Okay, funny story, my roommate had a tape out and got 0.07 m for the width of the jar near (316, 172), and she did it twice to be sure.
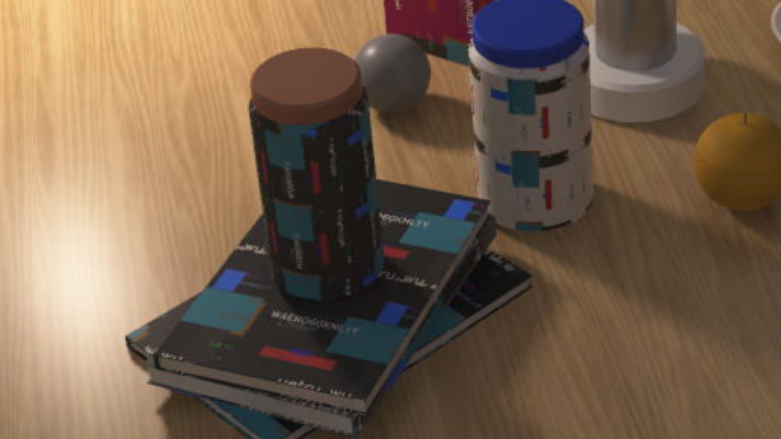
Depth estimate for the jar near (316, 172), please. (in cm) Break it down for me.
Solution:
True size: about 7.0 cm (your figure)
Opposite edges: (259, 180), (373, 167)
Size in the image = sqrt((373 - 259)^2 + (180 - 167)^2) = 115 px
Focal length: about 2090 px
Distance from the camera = focal length * true size / size in the image = 2090 * 7.0 / 115 = 127.2 cm
